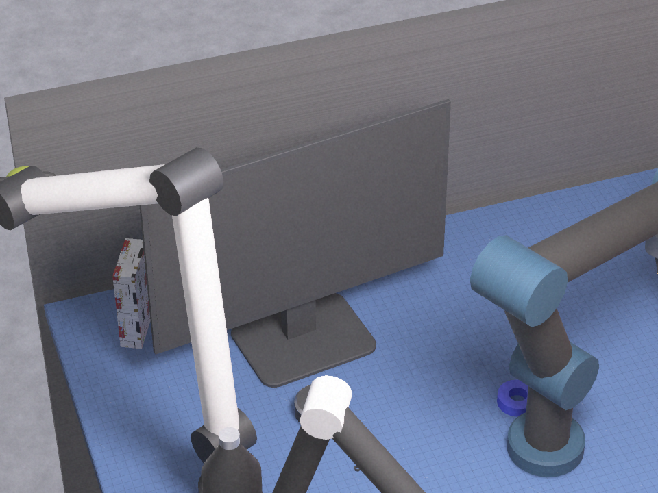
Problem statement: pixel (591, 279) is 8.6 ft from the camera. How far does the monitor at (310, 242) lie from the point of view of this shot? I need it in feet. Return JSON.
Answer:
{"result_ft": 7.9}
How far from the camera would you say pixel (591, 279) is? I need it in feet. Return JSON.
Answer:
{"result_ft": 8.6}
